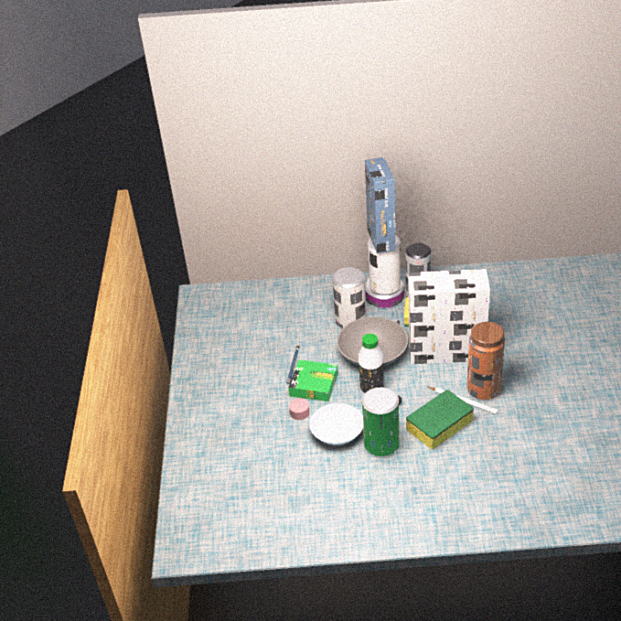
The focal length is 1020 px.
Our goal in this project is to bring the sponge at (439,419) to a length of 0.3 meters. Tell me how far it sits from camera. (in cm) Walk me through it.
Real size ≈ 11.6 cm
Edges: (415, 436), (464, 401)
Size in pixels = √((464 - 415)² + (436 - 401)²) = 60 px
Distance from the camera = focal length · real size / size in pixels = 1020 · 11.6 / 60 = 197.2 cm
